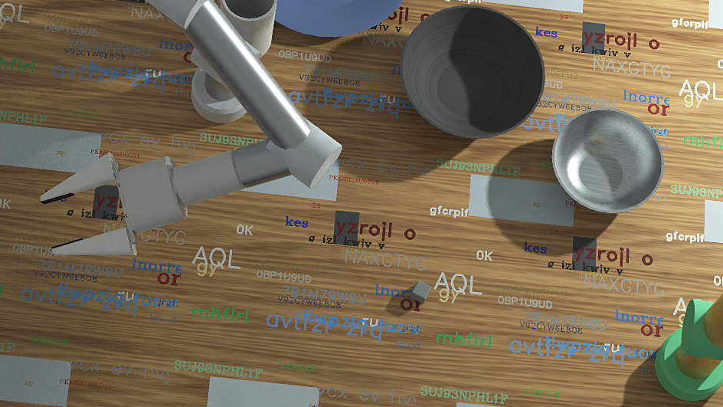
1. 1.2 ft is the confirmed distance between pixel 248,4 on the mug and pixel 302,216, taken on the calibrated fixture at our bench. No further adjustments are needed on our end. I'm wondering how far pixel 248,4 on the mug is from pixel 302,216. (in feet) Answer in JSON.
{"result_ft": 1.2}
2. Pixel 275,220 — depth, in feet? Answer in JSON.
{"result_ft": 11.9}
